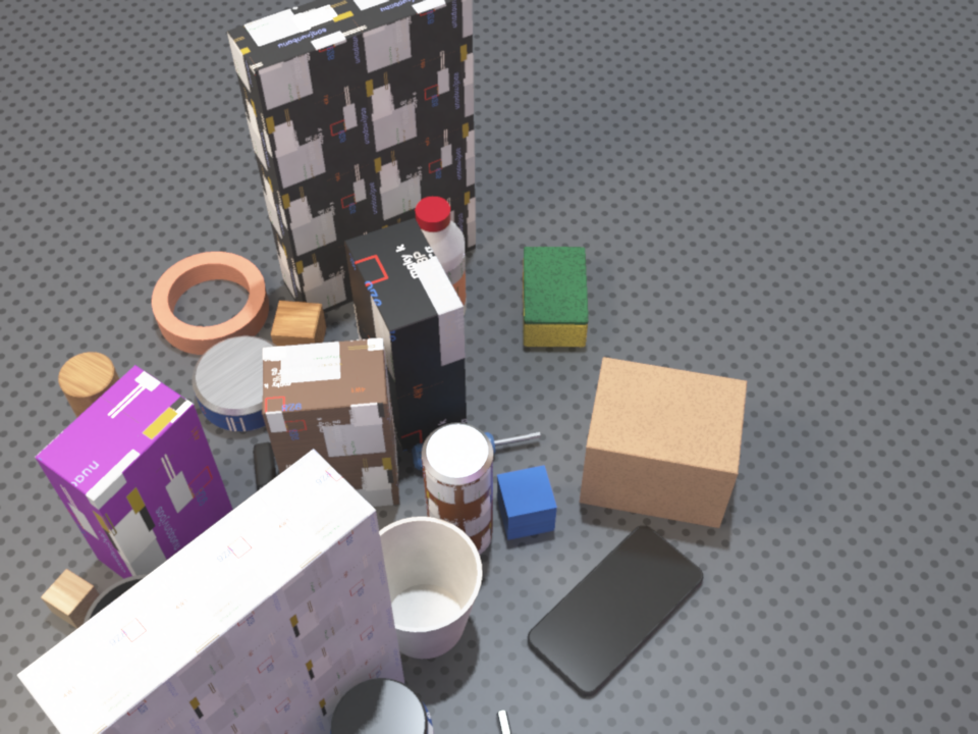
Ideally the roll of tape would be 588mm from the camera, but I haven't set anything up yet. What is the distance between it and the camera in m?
About 1.123 metres from the camera.
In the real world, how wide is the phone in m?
Looks like 0.07 metres.
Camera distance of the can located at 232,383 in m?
Roughly 1.022 metres from the viewpoint.
